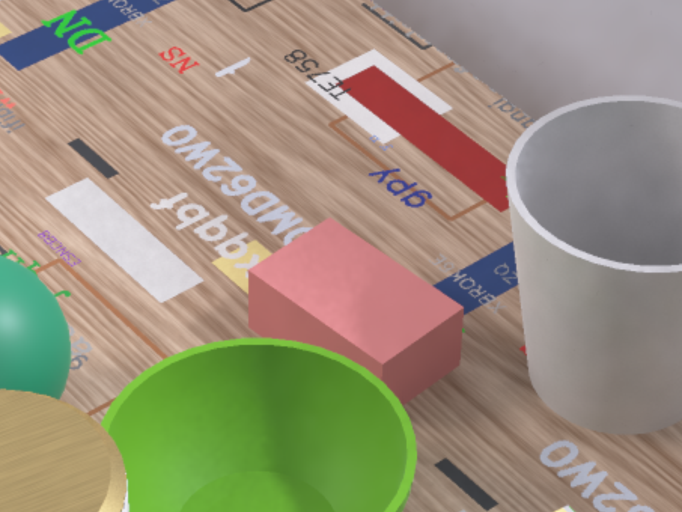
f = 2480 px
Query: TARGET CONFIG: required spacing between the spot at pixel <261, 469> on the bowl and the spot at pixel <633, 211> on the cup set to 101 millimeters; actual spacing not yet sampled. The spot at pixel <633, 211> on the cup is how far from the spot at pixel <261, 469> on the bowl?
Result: About 158 millimeters.
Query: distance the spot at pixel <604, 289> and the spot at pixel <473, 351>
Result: About 96 millimeters.
